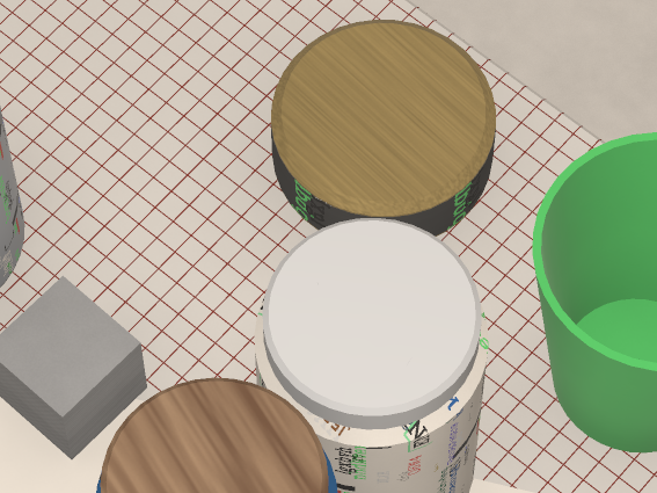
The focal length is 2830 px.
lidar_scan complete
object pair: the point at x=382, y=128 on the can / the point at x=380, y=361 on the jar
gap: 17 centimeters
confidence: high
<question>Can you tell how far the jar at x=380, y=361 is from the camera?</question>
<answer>about 92.1 centimeters</answer>
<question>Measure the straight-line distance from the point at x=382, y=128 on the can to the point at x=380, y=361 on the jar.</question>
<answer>17 centimeters</answer>
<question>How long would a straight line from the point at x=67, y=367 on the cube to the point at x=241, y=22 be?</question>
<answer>about 18.4 centimeters</answer>
